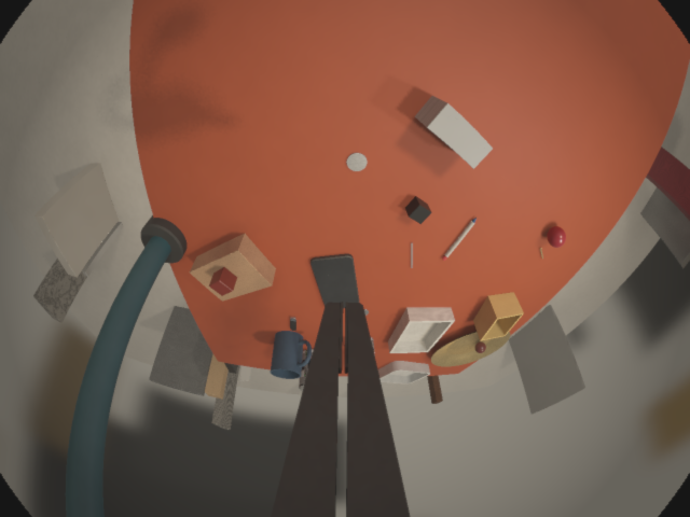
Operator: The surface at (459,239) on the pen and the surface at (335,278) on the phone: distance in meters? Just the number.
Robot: 0.215
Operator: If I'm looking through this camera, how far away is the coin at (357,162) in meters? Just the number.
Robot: 0.288
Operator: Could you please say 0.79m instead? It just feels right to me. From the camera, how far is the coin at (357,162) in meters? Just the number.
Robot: 0.288
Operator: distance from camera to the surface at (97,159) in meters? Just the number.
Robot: 1.003
